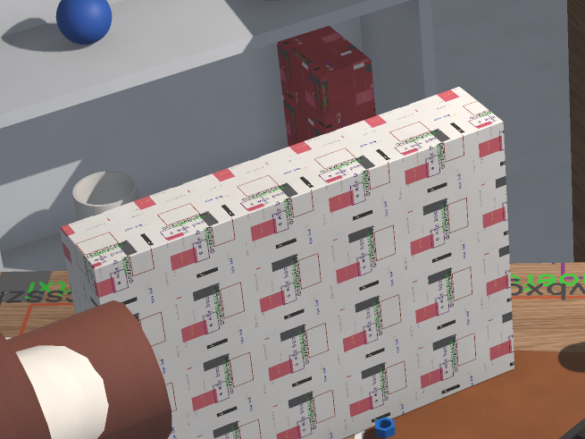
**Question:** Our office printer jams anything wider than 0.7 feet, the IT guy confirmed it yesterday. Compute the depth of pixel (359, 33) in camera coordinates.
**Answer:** 8.2 feet or so.

